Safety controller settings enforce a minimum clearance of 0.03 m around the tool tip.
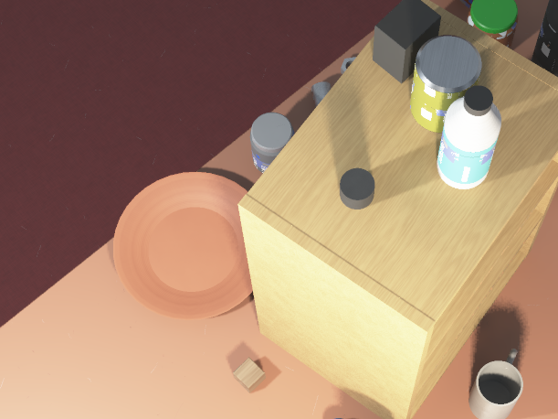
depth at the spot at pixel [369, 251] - 1.44 m
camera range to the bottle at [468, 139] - 1.35 m
